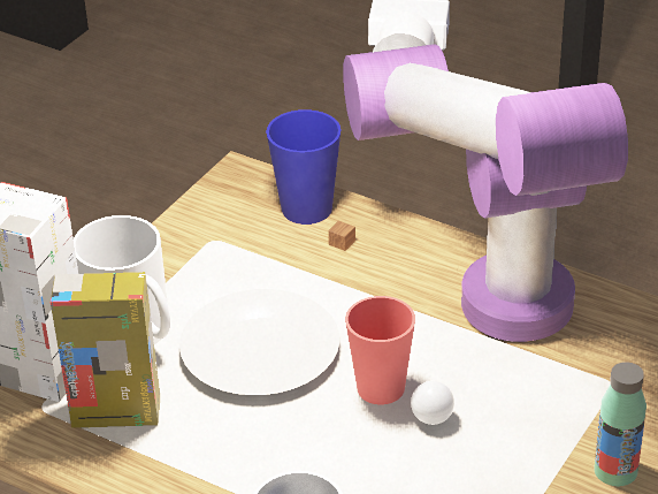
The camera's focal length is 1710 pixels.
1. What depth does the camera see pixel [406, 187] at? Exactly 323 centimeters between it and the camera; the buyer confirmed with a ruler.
323 centimeters.
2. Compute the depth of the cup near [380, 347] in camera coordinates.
165 centimeters.
